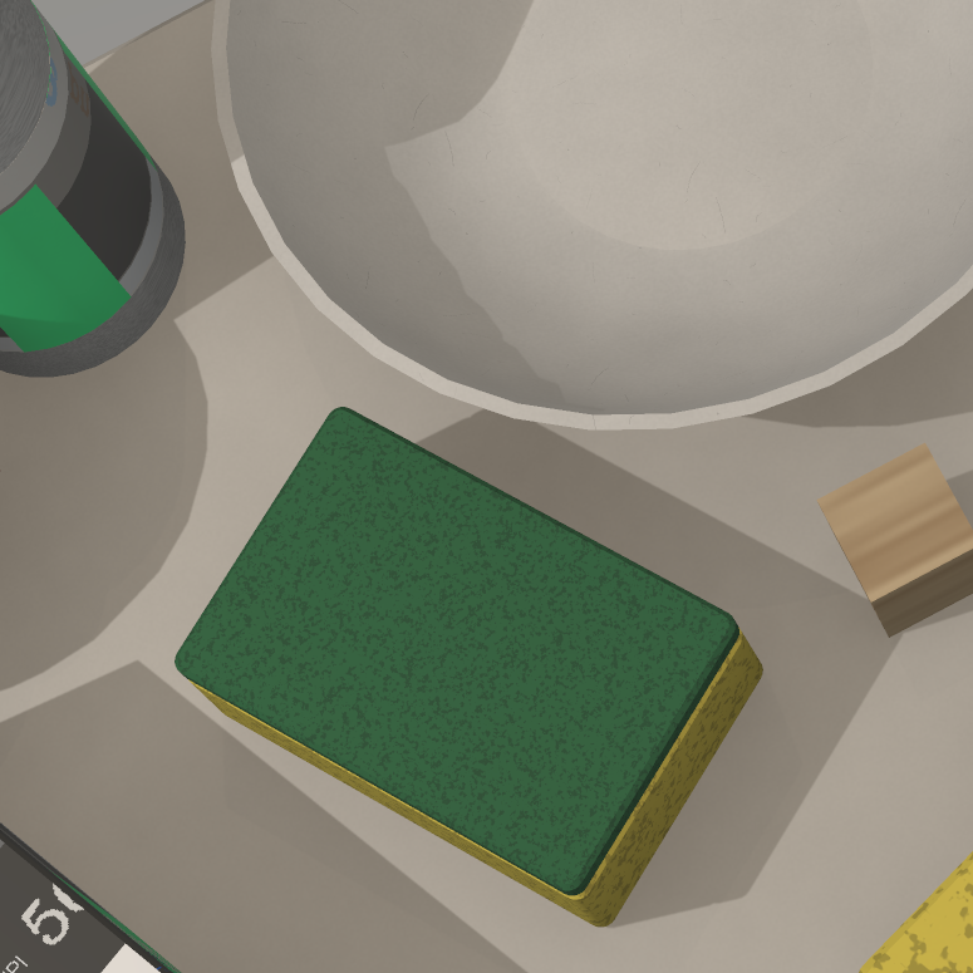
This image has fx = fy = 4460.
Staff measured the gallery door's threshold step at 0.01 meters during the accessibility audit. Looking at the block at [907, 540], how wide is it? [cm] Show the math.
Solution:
Distance ~ 82.6 cm
Edge pixels: (853, 568), (961, 511)
Size in the image = sqrt((961 - 853)**2 + (568 - 511)**2) = 122 px
True size = distance * size in the image / focal length = 82.6 * 122 / 4460 = 2.3 cm
